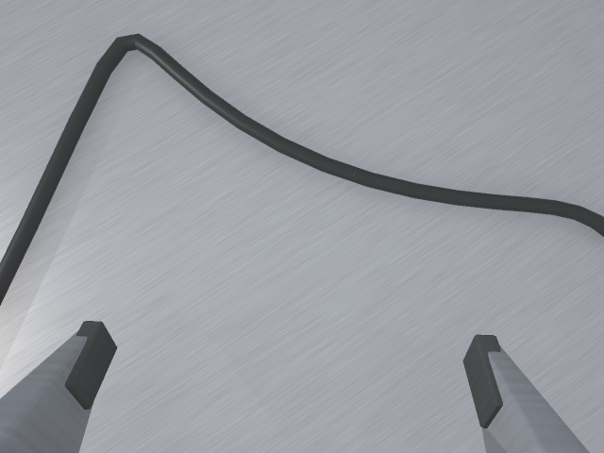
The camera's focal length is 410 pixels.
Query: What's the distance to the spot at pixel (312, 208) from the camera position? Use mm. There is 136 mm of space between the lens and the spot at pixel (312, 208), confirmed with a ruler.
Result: 136 mm
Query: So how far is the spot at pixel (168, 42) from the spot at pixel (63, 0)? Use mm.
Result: 39 mm
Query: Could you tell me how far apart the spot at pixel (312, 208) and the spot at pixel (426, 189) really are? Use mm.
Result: 38 mm
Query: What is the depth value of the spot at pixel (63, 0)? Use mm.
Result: 139 mm
